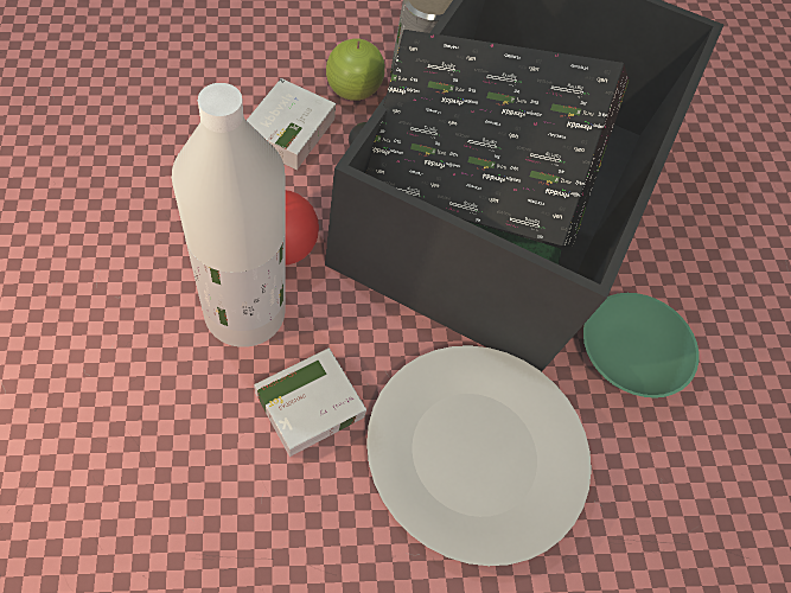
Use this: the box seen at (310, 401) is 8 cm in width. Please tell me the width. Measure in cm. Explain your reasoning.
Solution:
Actual span = 8.0 cm (from the question)
No estimate is needed, so the answer is 8.0 cm.
